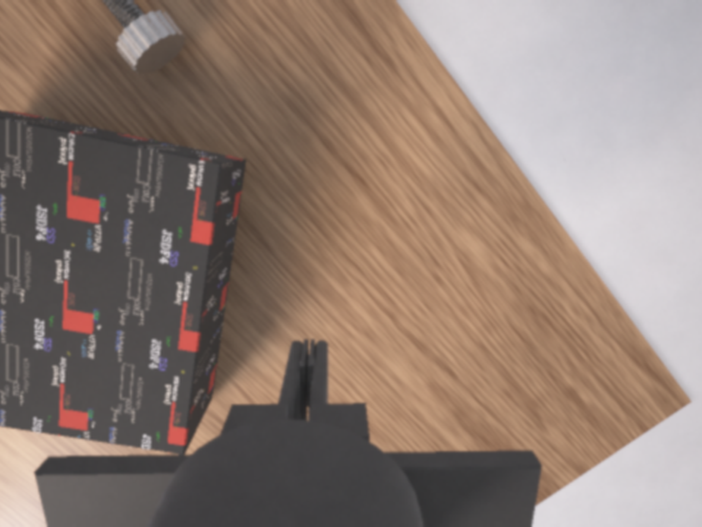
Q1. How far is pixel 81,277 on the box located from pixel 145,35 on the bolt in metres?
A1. 0.11 meters

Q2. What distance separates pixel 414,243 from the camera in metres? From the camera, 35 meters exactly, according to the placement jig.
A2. I think there's been a mix-up: it looks like 0.243 meters, not 35 meters.

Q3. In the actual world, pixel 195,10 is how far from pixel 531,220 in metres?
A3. 0.207 meters

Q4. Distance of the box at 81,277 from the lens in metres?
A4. 0.188 meters

